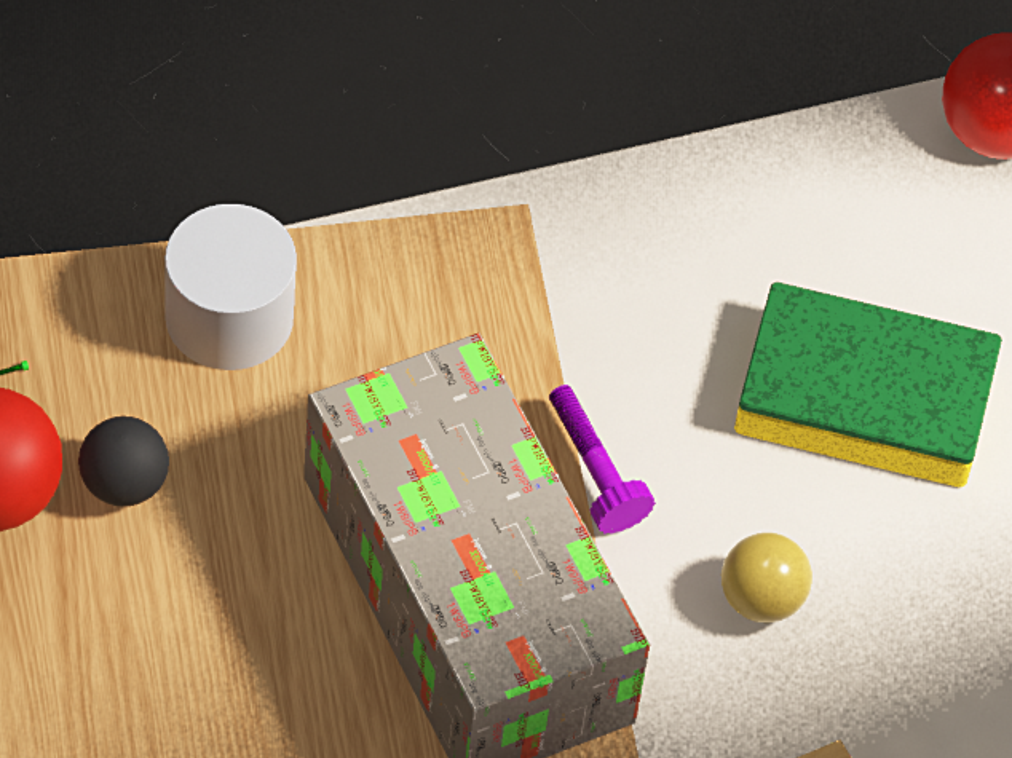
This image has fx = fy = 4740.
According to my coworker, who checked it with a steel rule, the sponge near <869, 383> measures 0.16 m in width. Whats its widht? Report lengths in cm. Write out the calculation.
Physical span = 16.0 cm (from the question)
There's nothing to calculate: the width is 16.0 cm.
